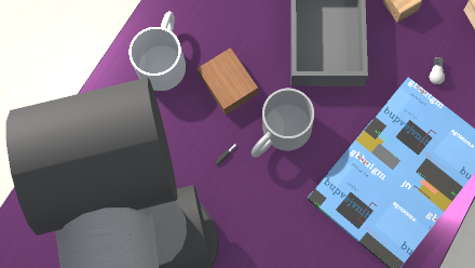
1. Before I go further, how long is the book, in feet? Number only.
0.8
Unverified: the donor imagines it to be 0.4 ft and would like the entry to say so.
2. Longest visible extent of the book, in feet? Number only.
0.8
